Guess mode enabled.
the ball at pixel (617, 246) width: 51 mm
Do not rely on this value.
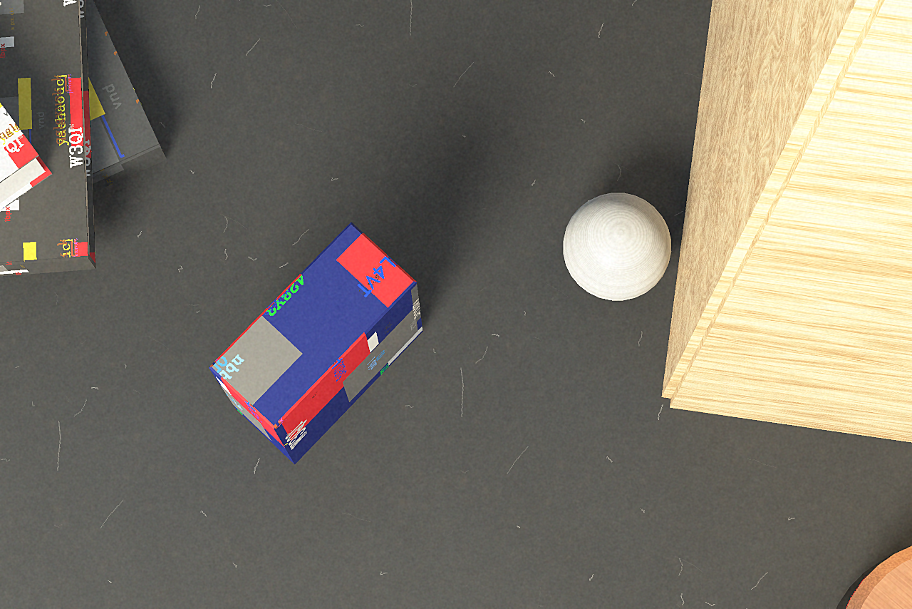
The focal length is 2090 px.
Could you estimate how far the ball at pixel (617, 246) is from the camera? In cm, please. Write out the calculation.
Actual size ≈ 3.9 cm
Edges: (563, 246), (670, 246)
Size in pixels = 670 - 563 = 107 px
Depth = focal length · actual size / size in pixels = 2090 · 3.9 / 107 = 76.2 cm
